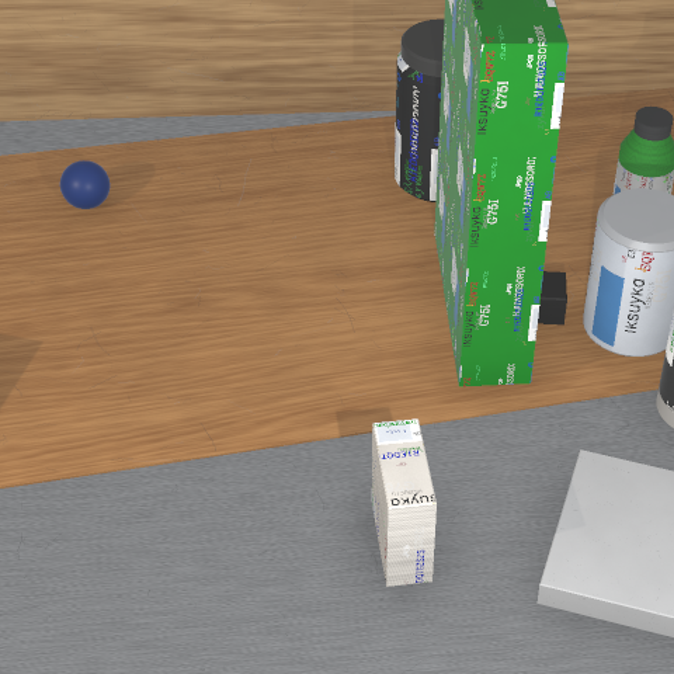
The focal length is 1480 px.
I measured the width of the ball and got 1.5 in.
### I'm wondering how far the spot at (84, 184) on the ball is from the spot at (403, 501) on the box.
18.2 in

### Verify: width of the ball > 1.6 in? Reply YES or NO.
NO

